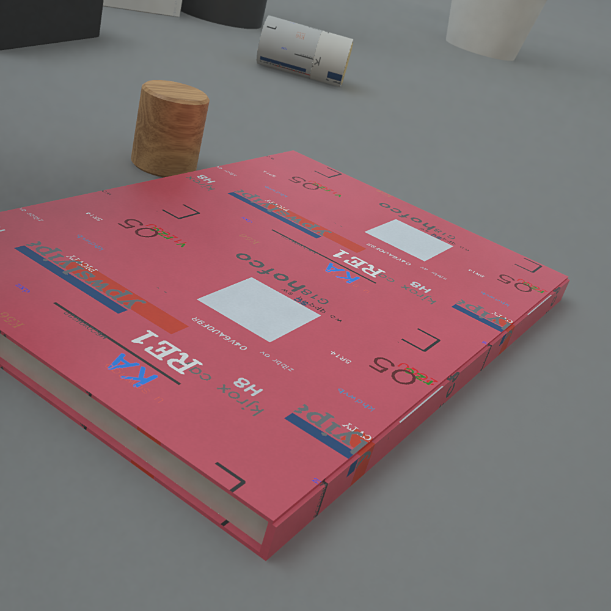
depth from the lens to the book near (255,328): 22.7 cm
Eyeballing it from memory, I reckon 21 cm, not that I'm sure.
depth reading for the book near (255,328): 22.7 cm
